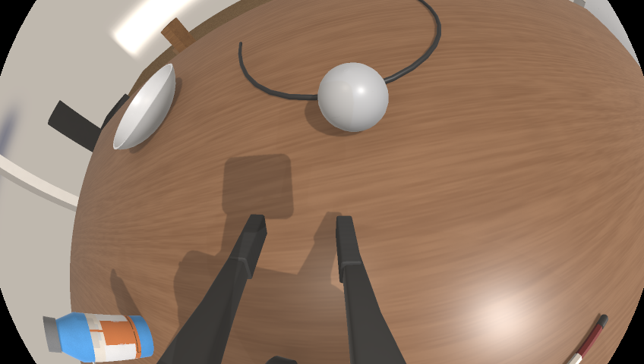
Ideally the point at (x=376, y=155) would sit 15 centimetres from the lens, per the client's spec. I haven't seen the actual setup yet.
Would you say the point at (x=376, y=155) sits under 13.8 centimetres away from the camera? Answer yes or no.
yes
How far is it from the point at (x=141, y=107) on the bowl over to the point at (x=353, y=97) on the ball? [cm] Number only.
36.2
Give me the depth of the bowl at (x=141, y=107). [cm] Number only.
24.6
